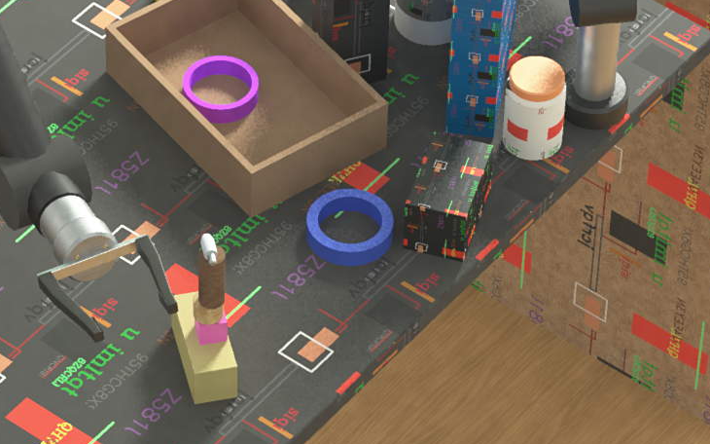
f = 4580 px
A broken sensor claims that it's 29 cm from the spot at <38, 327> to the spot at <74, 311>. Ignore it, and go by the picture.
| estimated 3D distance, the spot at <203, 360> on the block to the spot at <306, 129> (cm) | 44 |
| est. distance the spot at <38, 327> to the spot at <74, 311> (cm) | 32 |
